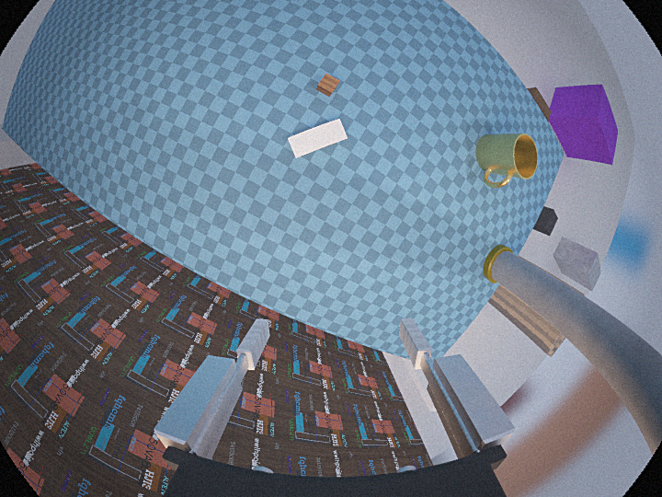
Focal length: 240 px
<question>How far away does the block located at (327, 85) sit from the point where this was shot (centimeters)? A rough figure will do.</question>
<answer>28 centimetres</answer>
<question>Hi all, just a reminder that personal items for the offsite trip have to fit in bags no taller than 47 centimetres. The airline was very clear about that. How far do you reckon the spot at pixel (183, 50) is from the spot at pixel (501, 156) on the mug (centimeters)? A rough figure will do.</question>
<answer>55 centimetres</answer>
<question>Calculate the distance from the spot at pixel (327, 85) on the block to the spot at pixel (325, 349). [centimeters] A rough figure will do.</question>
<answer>62 centimetres</answer>
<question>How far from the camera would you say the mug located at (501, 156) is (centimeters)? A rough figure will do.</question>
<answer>30 centimetres</answer>
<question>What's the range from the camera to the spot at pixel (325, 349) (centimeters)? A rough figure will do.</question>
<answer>63 centimetres</answer>
